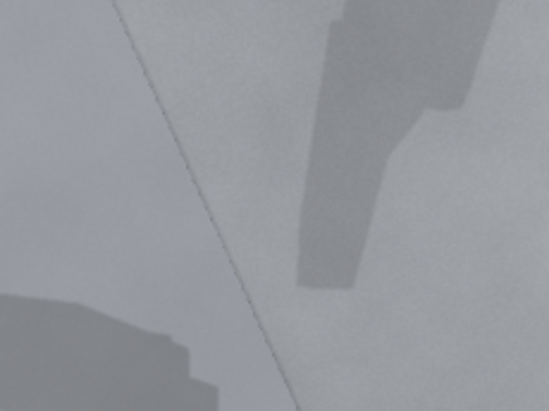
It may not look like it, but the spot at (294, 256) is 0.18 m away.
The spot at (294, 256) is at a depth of 0.18 m.
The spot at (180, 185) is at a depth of 0.17 m.
